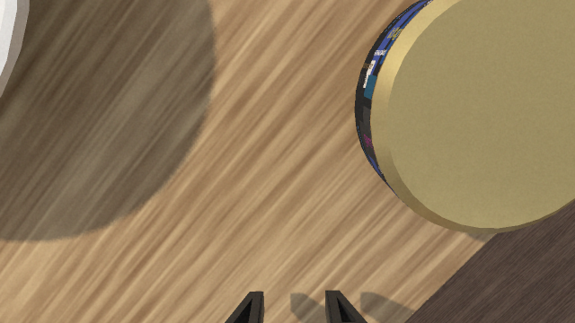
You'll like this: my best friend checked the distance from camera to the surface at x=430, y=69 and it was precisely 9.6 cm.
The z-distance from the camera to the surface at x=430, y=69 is 9.6 cm.
